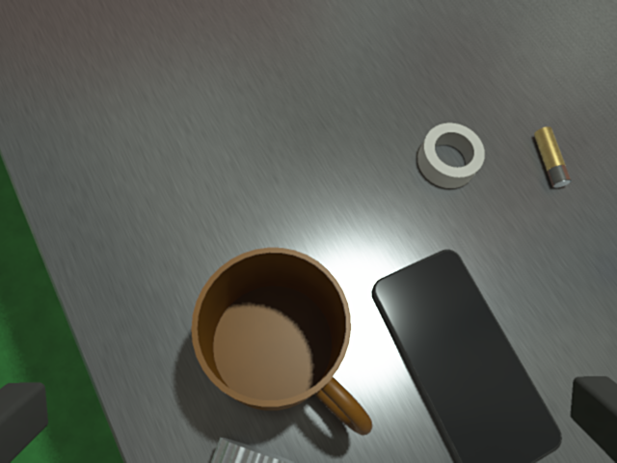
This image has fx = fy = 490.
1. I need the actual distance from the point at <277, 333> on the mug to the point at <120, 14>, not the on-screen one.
30.5 cm
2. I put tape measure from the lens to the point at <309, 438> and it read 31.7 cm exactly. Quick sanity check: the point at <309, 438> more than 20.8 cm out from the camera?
yep
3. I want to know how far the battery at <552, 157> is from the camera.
39.1 cm
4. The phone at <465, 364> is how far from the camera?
33.2 cm
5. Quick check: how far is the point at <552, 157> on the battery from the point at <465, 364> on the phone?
18.6 cm
